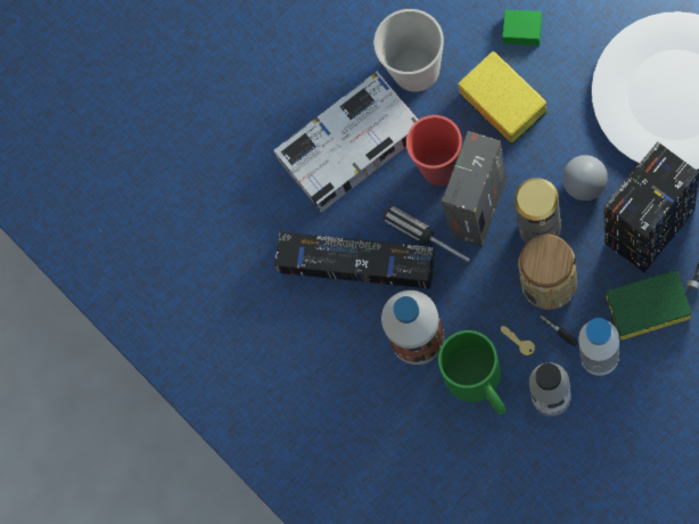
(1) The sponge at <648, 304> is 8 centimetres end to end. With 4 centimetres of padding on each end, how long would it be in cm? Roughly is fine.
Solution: 16 centimetres
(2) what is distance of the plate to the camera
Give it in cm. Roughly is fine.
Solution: 234 centimetres
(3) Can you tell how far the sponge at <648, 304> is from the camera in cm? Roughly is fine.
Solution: 225 centimetres
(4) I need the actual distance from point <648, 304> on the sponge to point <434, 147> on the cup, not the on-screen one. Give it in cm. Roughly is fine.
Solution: 29 centimetres
